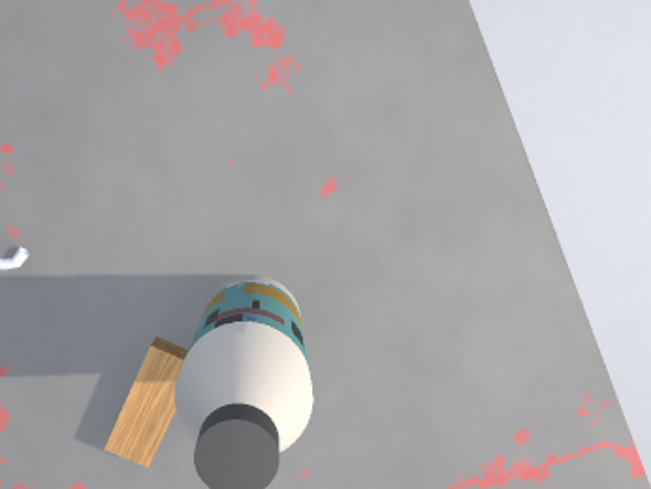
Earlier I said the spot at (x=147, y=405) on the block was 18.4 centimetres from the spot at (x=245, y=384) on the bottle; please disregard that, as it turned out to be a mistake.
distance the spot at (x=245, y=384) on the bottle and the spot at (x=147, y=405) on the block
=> roughly 15.1 centimetres
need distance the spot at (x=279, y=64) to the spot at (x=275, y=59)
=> My estimate is 0.4 centimetres.
